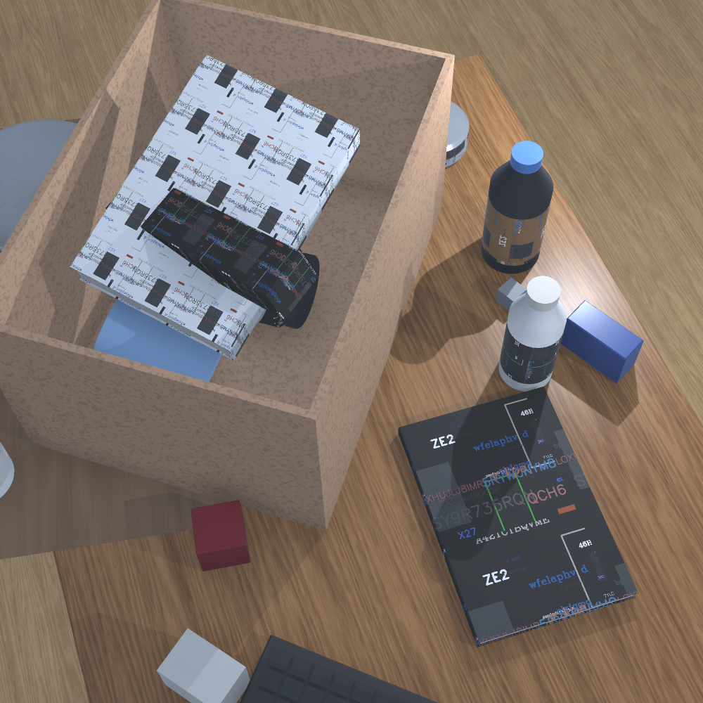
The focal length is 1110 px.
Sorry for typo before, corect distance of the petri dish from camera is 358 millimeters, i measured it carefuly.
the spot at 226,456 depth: 948 millimeters
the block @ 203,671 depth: 911 millimeters
